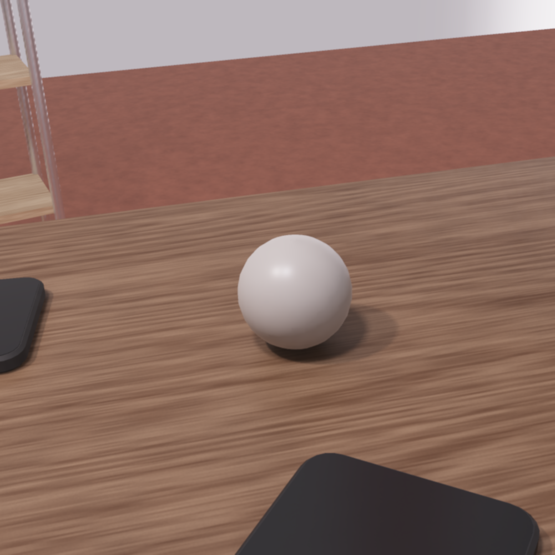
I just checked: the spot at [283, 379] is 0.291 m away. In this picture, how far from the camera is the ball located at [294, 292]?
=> 0.283 m
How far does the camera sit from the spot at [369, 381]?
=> 0.288 m
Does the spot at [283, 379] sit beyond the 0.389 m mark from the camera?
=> nope
